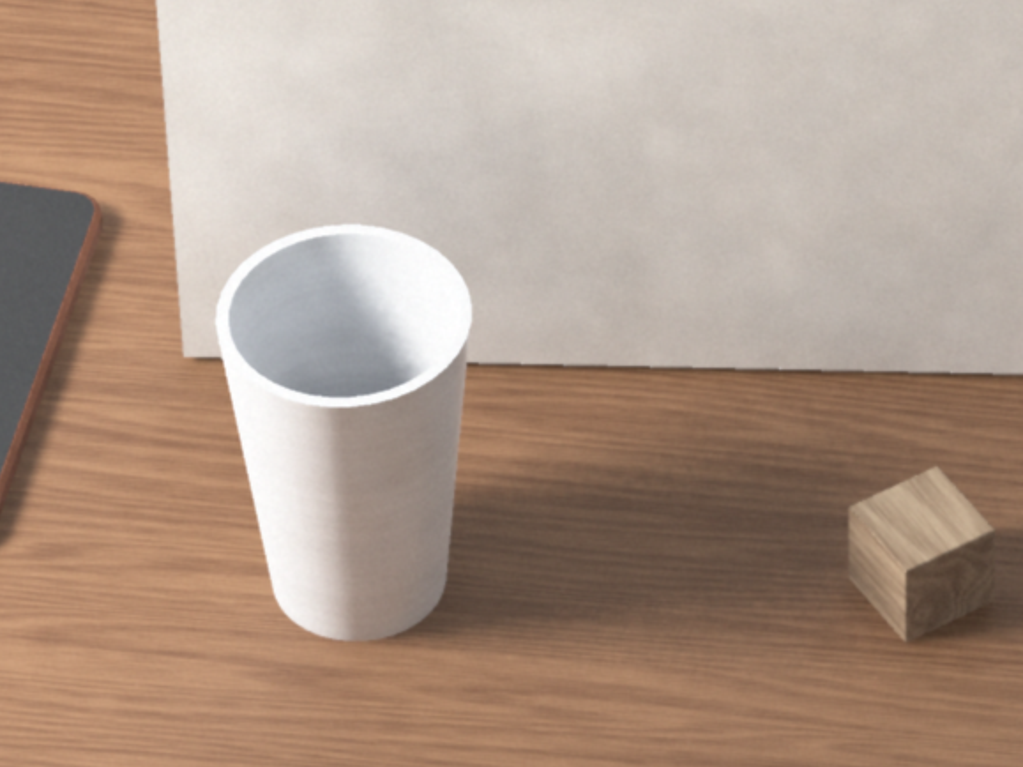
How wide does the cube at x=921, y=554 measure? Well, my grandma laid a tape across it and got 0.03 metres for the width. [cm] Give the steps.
Physical span ≈ 3.0 cm (from the question)
There's nothing to calculate: the width is 3.0 cm.
